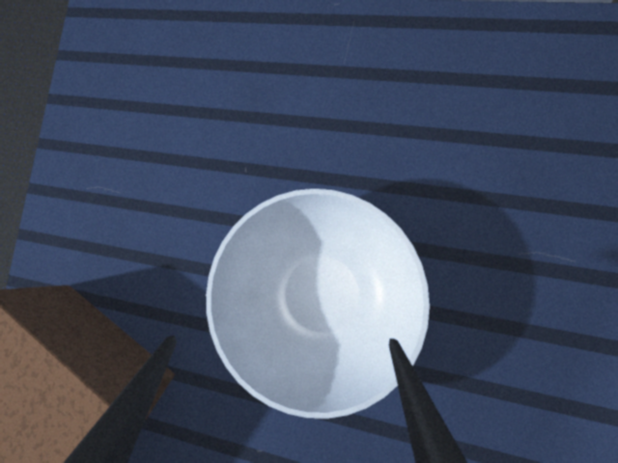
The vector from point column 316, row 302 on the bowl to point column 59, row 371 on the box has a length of 16.4 centimeters.
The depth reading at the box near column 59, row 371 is 21.3 centimeters.
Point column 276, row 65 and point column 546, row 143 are 20.1 centimeters apart.
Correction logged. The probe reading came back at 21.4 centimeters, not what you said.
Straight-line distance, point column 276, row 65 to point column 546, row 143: 21.4 centimeters.
